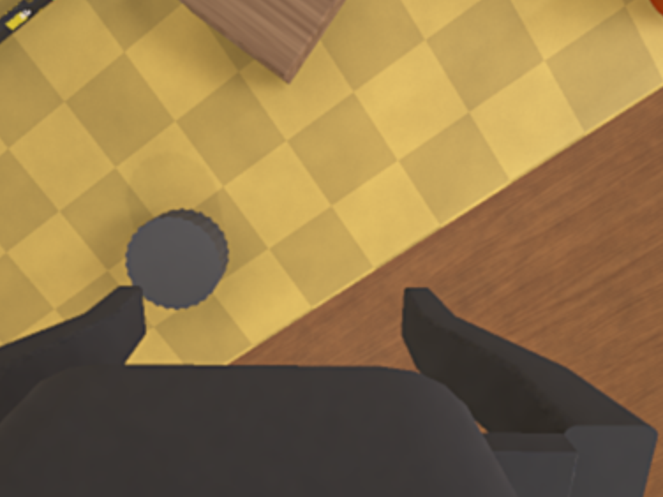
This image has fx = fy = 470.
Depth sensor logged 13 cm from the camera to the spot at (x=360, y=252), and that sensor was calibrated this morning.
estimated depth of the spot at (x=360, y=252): 13 cm
